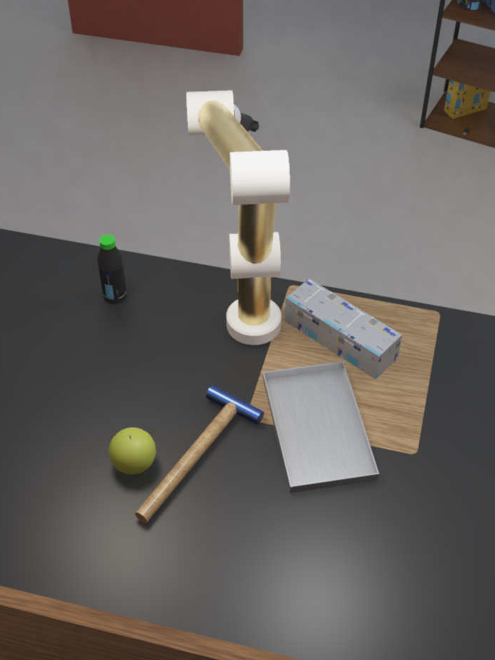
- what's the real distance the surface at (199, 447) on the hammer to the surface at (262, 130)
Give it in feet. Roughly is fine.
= 7
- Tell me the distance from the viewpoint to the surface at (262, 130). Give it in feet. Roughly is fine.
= 12
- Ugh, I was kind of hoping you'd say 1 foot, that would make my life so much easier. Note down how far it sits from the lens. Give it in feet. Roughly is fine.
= 12
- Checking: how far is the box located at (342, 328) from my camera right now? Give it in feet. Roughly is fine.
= 6
